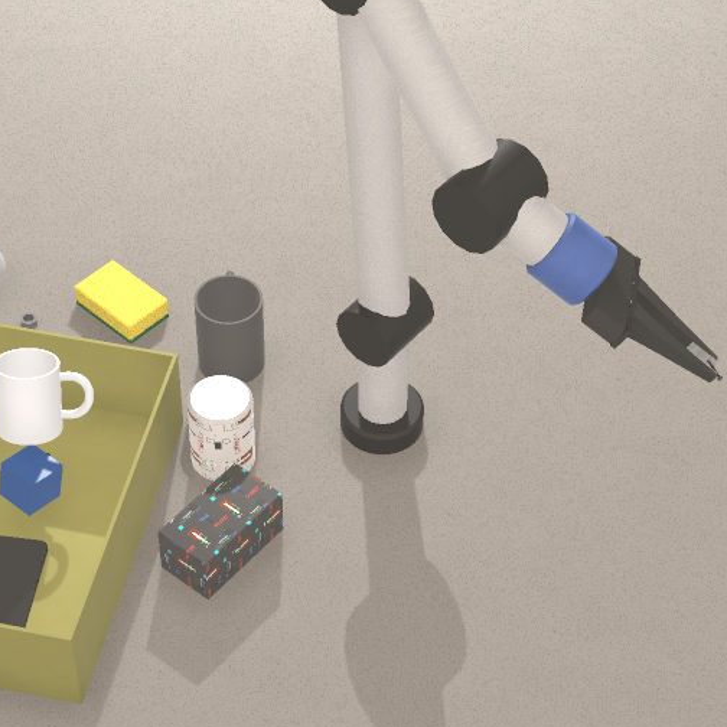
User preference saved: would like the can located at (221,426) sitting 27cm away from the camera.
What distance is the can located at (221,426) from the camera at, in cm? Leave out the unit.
221
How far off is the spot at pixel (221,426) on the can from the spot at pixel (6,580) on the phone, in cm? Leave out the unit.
29
